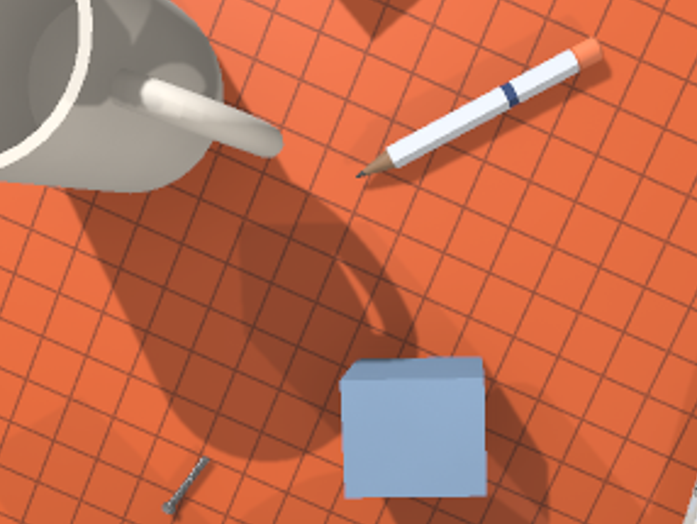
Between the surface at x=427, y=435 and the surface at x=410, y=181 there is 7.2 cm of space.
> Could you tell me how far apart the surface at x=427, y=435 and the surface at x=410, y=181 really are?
7.2 cm
